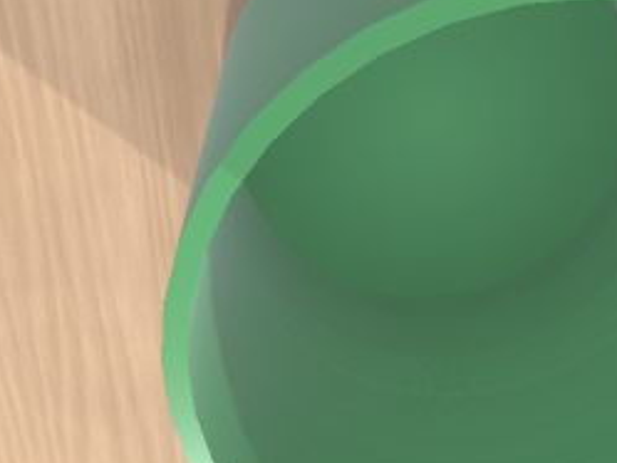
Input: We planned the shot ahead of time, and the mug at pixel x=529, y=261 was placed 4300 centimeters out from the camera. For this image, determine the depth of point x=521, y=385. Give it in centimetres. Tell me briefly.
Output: Estimated at 17.3 centimeters.
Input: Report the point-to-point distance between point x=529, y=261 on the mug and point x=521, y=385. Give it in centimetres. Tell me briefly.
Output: Close to 4.1 centimeters.
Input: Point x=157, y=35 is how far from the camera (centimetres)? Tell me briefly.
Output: Depth: 19 centimeters.
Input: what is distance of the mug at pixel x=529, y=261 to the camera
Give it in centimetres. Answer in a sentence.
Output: Roughly 20.7 centimeters. The 4300 centimeters figure must have the wrong number or unit.
